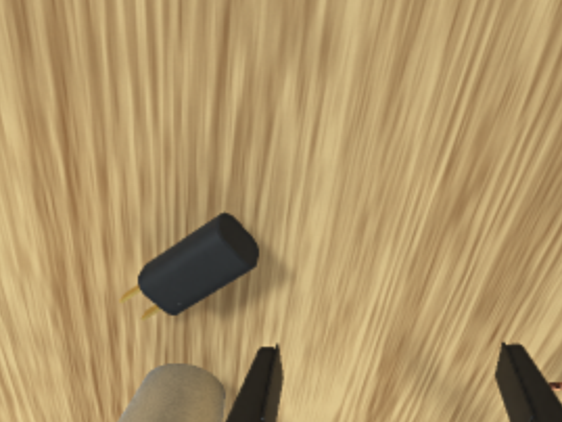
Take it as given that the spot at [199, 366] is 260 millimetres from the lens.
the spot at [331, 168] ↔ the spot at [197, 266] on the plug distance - 69 millimetres.
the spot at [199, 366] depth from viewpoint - 260 millimetres.
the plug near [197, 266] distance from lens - 201 millimetres.
